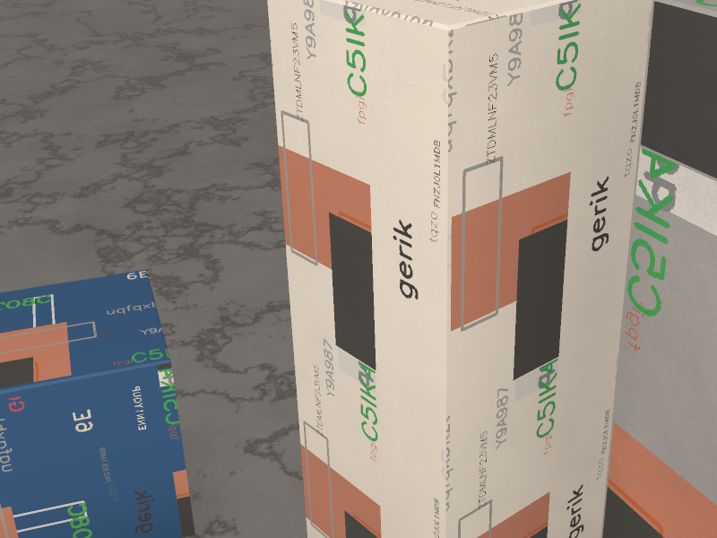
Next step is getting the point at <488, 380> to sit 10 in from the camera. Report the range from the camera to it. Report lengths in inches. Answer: Around 10.4 in.
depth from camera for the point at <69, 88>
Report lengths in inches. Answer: Around 35.8 in.
